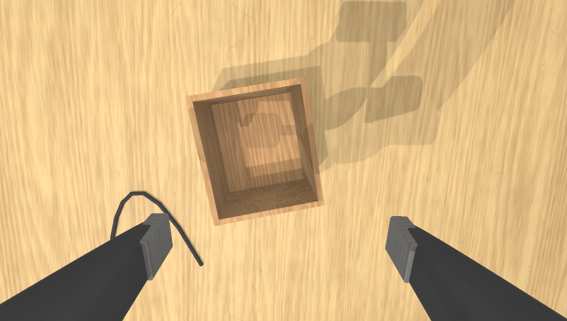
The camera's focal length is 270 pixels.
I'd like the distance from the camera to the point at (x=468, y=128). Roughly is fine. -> 29 cm
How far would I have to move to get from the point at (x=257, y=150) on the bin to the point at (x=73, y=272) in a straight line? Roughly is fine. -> 19 cm
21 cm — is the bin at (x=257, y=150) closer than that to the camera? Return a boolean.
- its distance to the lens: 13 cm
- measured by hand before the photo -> true
